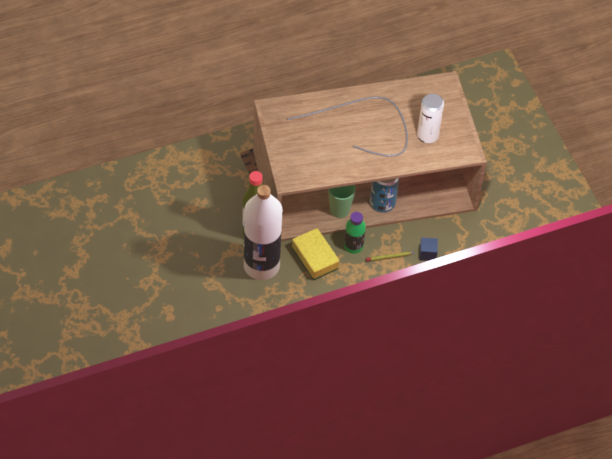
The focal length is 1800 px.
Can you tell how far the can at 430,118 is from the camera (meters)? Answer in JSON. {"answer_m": 4.25}
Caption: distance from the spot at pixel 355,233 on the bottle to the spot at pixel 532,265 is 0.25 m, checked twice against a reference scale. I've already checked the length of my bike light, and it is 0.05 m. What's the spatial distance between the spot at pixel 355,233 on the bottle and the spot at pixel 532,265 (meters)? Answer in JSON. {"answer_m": 0.25}
